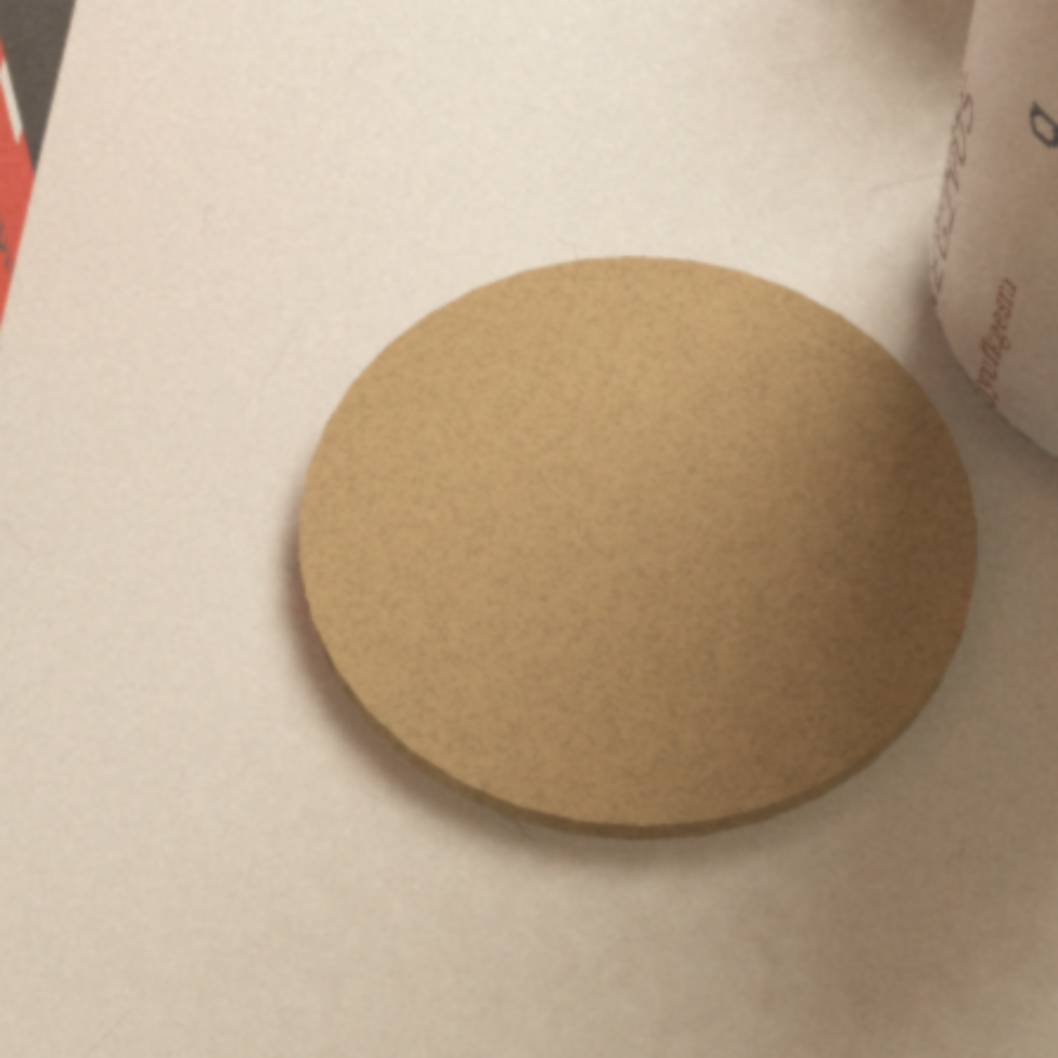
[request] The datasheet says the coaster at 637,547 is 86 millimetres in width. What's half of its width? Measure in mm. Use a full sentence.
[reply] Going by the figure you gave, it's 43 millimetres.
